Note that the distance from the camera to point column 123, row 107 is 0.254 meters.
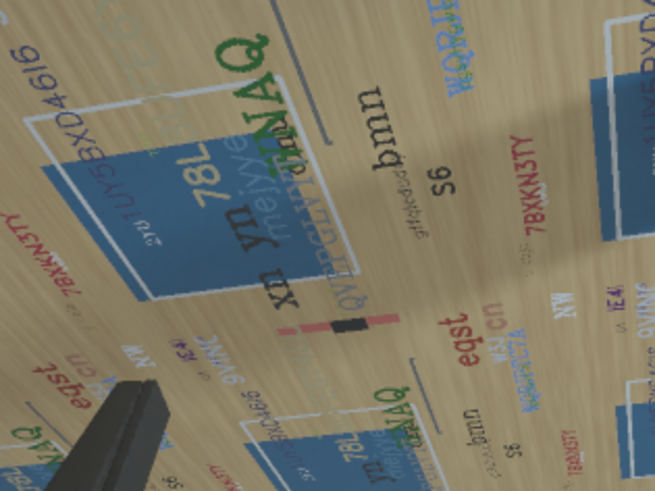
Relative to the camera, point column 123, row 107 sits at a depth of 0.254 meters.
